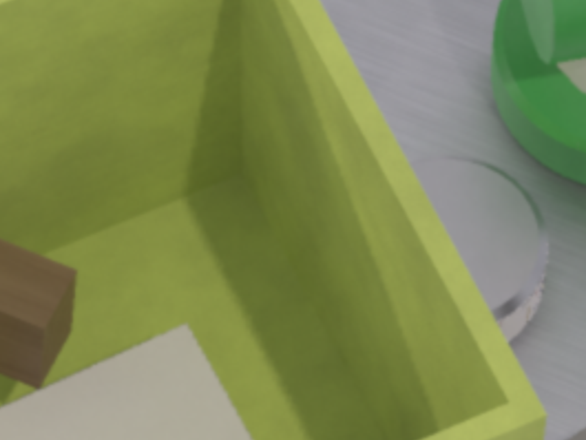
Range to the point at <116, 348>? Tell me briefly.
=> It's roughly 2.02 meters from the lens.
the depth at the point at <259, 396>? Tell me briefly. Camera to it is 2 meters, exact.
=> The camera is 2 meters from the point at <259, 396>.
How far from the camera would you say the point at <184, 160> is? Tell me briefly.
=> The camera is 2.02 meters from the point at <184, 160>.
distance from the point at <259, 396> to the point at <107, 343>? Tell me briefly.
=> I get 0.07 meters.
